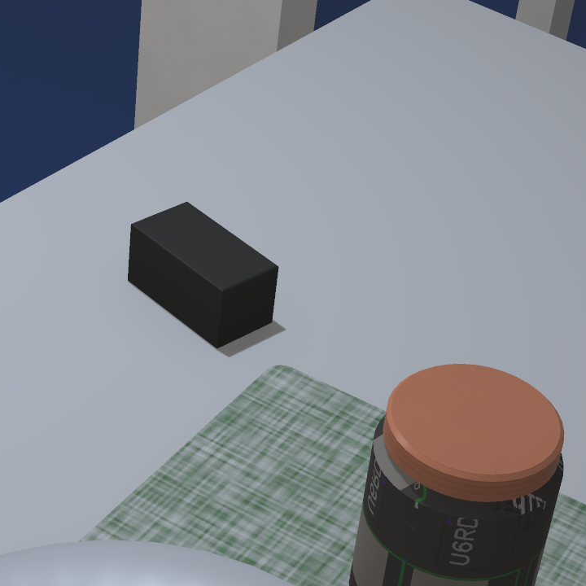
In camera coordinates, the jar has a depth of 70.8 cm.
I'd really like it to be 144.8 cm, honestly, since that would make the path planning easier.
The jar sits 70.8 cm from the camera.
